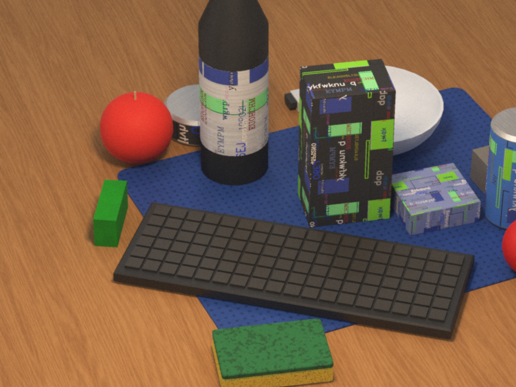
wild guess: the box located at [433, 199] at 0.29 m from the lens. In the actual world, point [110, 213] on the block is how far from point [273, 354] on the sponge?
~0.28 m
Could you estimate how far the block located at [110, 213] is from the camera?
~2.16 m
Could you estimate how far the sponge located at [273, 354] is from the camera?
~2 m
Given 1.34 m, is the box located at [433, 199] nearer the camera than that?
no
